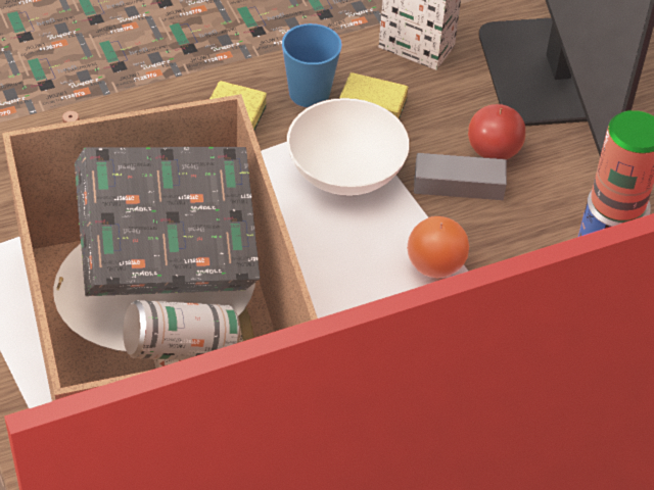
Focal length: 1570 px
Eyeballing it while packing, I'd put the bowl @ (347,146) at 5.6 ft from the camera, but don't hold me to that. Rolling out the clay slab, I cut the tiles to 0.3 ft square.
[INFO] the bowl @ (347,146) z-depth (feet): 7.3
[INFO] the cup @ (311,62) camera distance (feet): 7.5
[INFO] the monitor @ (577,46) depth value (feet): 7.1
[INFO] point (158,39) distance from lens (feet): 10.8
